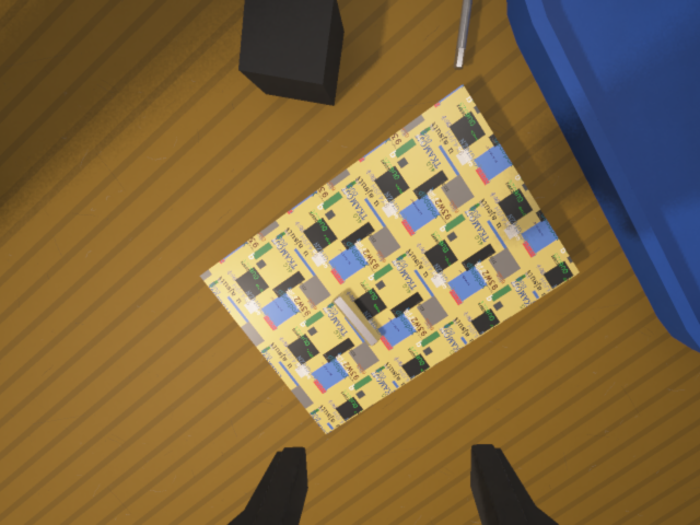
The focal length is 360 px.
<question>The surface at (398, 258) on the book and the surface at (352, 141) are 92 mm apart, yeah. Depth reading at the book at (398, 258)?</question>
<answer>It's 255 mm away.</answer>
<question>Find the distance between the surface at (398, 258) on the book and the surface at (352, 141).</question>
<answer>Straight line: 92 mm.</answer>
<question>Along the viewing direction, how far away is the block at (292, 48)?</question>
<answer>It's 213 mm away.</answer>
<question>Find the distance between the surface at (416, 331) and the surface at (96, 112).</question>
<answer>It comes to 282 mm.</answer>
